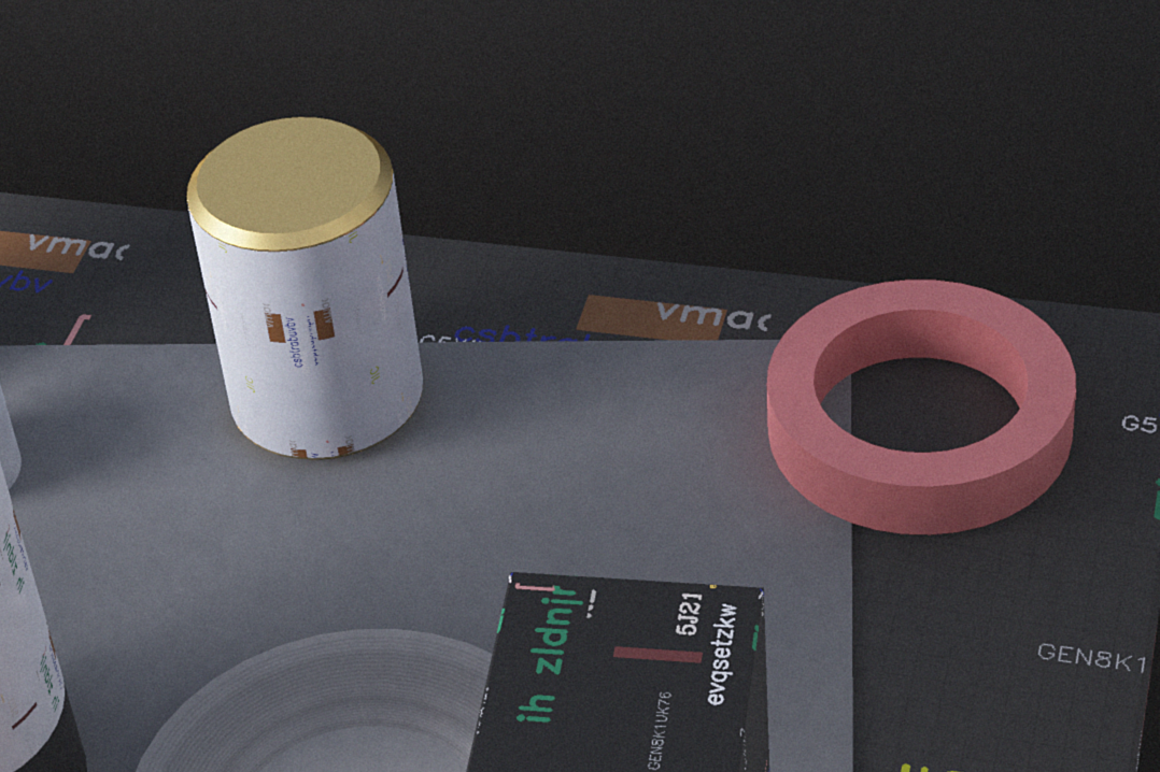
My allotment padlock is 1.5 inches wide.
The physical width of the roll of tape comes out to 4 inches.
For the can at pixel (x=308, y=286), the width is 3 inches.
